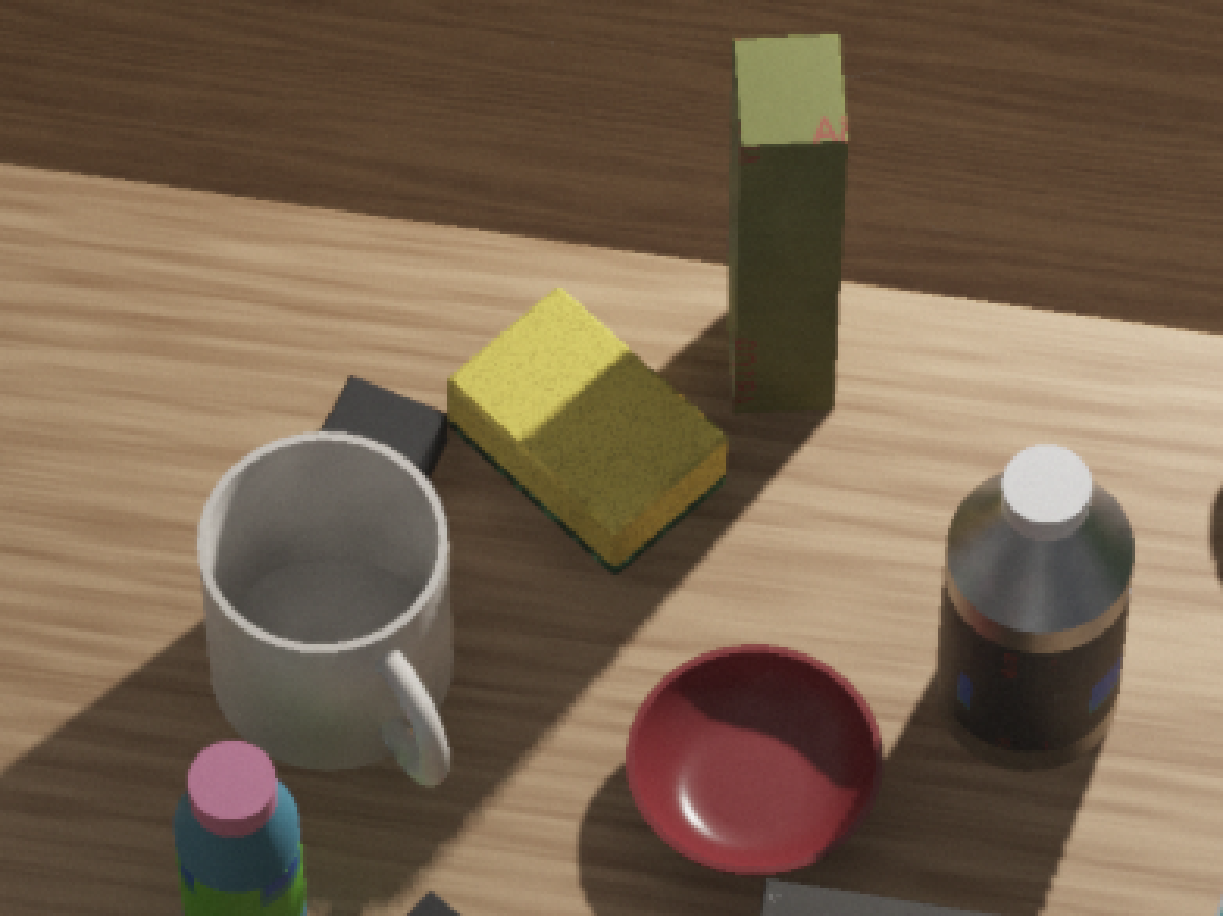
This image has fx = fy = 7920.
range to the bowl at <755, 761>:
280 cm
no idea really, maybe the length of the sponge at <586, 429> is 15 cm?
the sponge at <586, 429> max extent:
9 cm
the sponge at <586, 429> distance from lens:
282 cm
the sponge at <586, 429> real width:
6 cm
